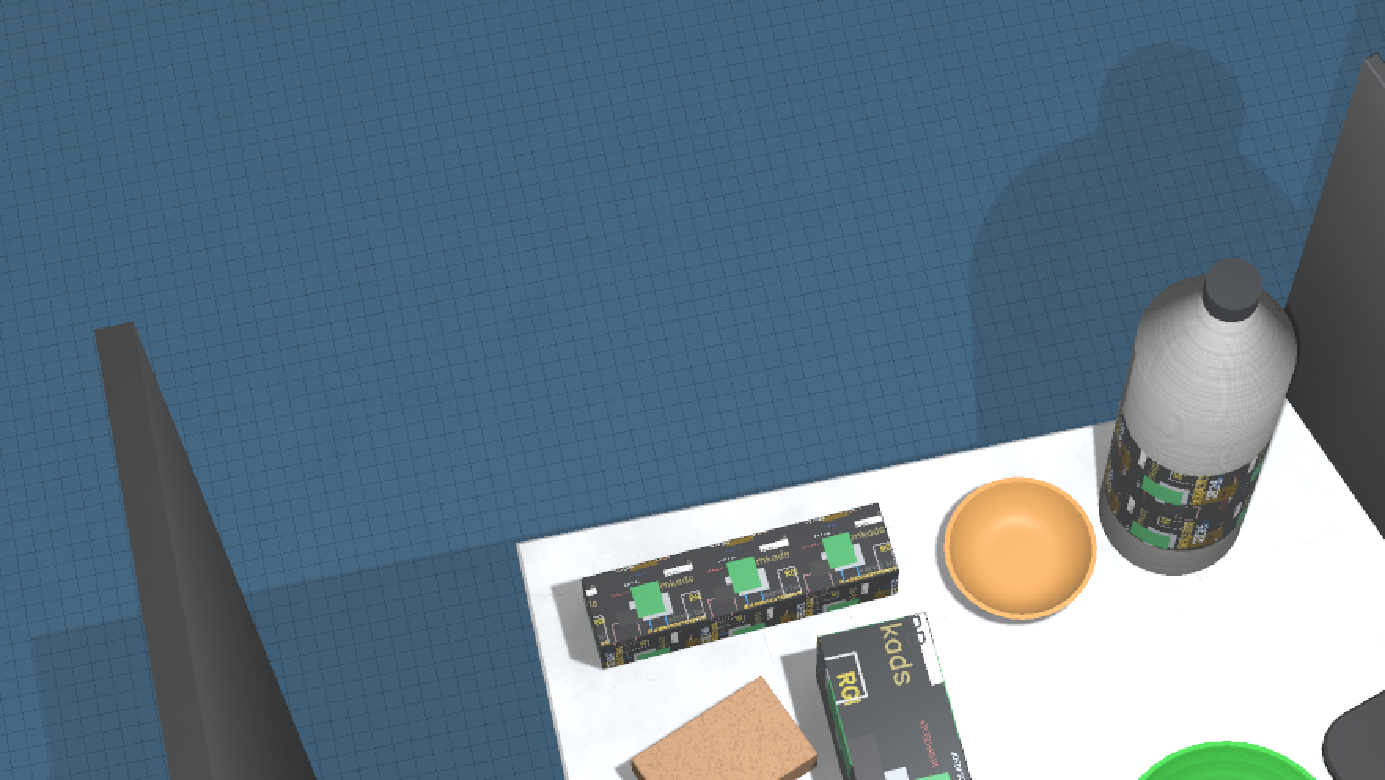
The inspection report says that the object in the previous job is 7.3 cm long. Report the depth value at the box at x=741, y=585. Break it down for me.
True size ≈ 18.3 cm
Opposite edges: (591, 624), (890, 547)
Size in pixels = √((890 − 591)² + (624 − 547)²) = 309 px
Focal length ≈ 3500 px
Distance from the camera = focal length × true size / size in pixels = 3500 × 18.3 / 309 = 207.3 cm
